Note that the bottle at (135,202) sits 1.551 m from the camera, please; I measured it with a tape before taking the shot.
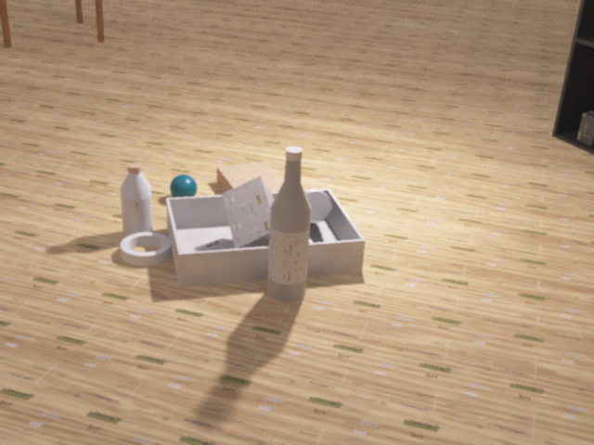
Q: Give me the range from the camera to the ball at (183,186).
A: 1.744 m.
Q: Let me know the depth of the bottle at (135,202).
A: 1.551 m.
